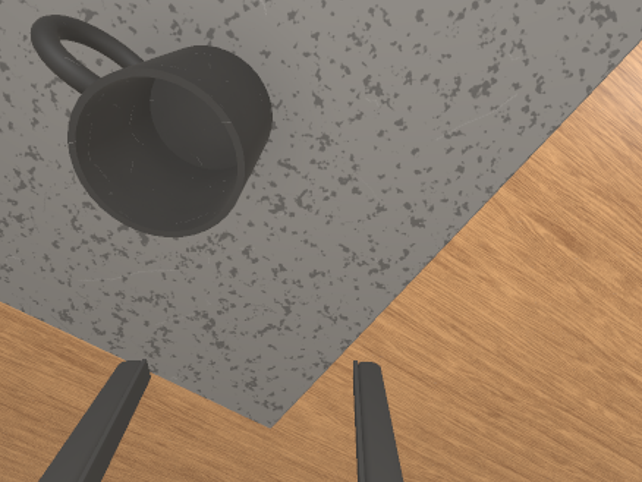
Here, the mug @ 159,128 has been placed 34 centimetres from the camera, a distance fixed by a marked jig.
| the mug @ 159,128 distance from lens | 34 centimetres |
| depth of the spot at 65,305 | 43 centimetres |
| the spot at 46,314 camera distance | 43.6 centimetres |
